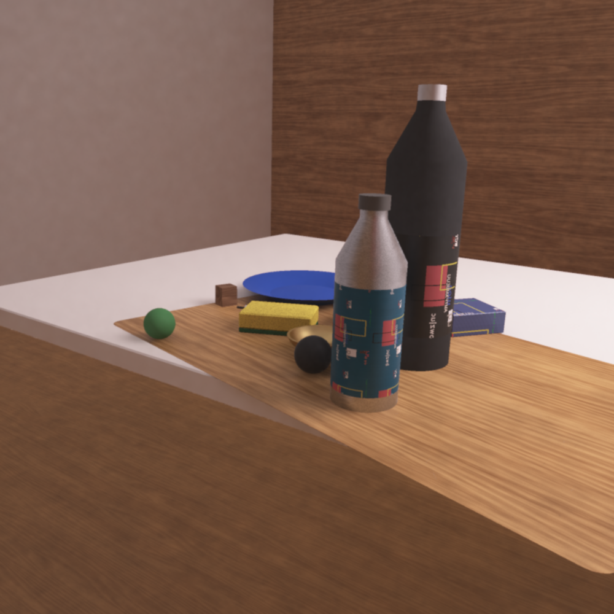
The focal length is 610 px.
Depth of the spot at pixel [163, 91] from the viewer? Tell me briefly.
Approximately 3686 millimeters.
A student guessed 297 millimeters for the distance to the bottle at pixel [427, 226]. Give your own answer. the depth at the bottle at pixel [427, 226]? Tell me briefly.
Approximately 655 millimeters.
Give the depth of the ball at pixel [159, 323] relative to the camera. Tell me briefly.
Estimated at 761 millimeters.
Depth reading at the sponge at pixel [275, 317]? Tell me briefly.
About 804 millimeters.
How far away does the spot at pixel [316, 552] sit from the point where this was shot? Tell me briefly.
Approximately 1377 millimeters.
